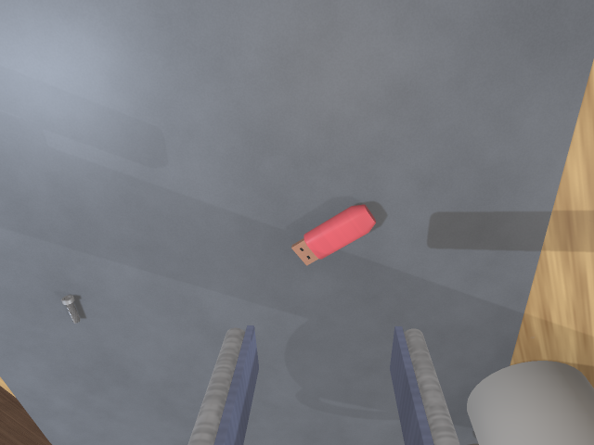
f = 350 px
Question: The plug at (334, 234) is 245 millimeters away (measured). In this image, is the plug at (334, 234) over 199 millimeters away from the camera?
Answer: Yes.

